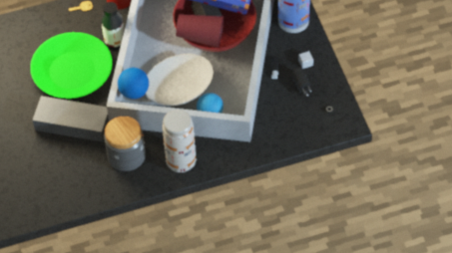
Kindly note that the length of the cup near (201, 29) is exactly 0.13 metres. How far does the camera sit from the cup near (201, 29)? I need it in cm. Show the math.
Actual size = 13.0 cm (as stated)
Edge pixels: (177, 23), (222, 32)
Size in the image = √((222 − 177)² + (32 − 23)²) = 46 px
Focal length ≈ 1470 px
Depth = focal length × actual size / size in the image = 1470 × 13.0 / 46 = 415.4 cm
